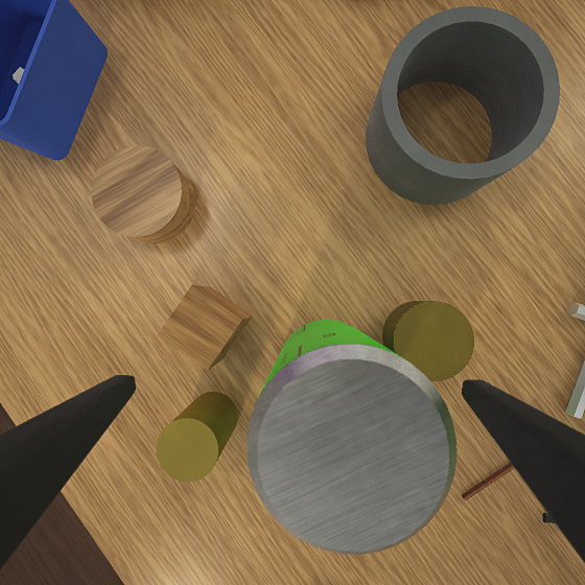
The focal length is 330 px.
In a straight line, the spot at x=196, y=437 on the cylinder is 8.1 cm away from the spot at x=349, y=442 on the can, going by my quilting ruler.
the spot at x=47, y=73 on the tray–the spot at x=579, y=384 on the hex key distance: 29.1 cm
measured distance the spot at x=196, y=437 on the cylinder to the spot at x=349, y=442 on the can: 8.1 cm
